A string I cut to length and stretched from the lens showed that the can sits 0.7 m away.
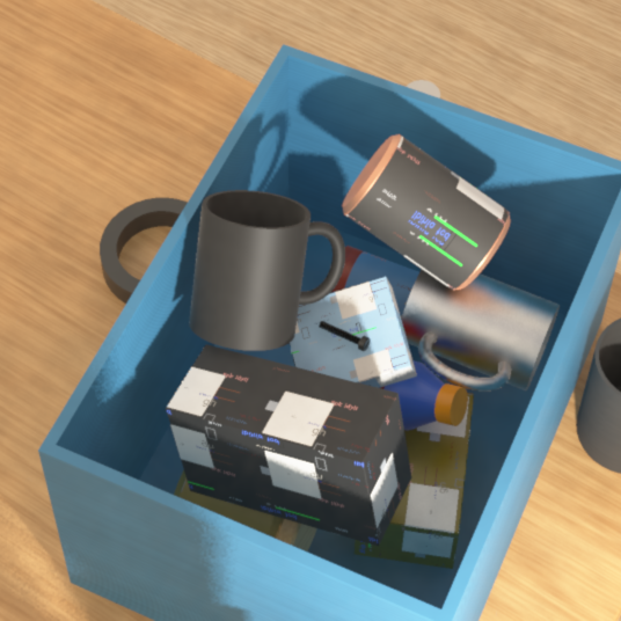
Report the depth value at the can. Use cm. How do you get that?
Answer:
Distance from the camera = 70.0 cm (given)
So the depth is 70.0 cm.
